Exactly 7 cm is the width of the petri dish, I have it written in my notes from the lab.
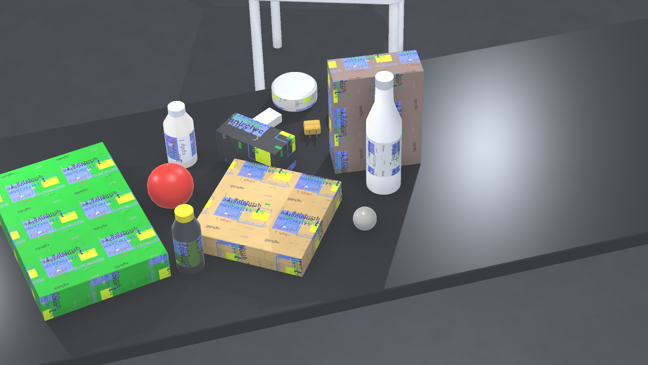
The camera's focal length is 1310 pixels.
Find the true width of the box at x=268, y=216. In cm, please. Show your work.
Depth ≈ 218.6 cm
Opposite edges: (207, 201), (325, 230)
Span in pixels = √((325 - 207)² + (230 - 201)²) = 122 px
Real span = depth · span in pixels / focal length = 218.6 · 122 / 1310 = 20.4 cm
